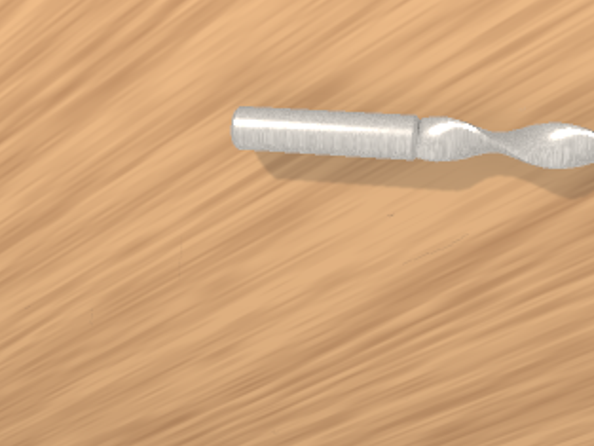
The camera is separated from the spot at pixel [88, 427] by 37 centimetres.
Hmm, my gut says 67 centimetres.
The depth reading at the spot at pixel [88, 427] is 37 centimetres.
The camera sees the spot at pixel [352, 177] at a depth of 29 centimetres.
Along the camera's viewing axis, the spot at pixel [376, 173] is 29 centimetres out.
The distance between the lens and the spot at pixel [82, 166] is 31 centimetres.
